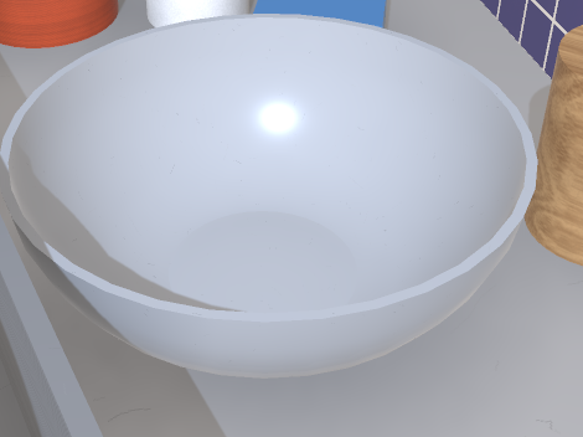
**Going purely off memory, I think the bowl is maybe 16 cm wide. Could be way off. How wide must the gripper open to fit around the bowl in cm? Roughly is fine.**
About 15 cm across.

